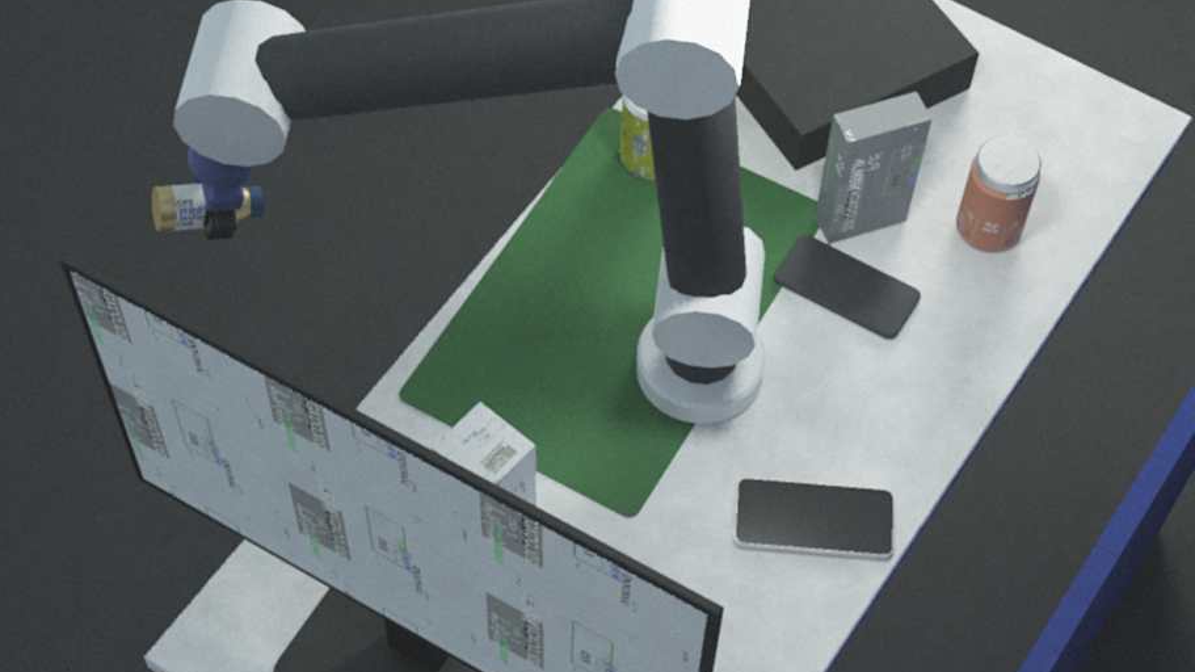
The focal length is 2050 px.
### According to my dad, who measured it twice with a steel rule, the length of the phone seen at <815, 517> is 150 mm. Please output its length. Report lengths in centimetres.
15 centimeters

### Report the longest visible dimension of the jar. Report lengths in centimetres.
12 centimeters

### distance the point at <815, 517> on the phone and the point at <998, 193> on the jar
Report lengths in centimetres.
38 centimeters

